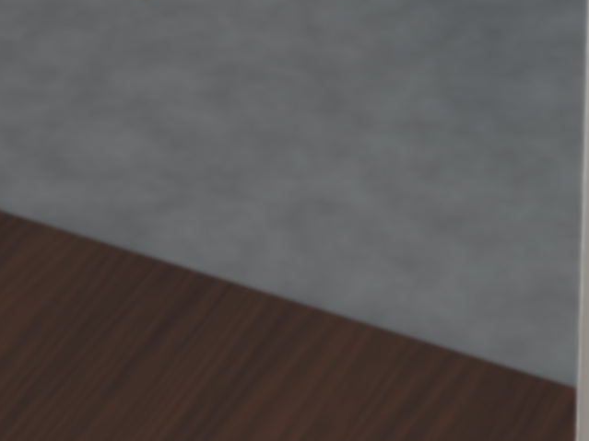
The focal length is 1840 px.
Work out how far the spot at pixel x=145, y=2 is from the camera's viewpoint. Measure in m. Maybe 2.44 metres.
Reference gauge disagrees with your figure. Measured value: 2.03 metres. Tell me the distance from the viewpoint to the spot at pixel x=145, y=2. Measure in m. The depth is 2.03 metres.
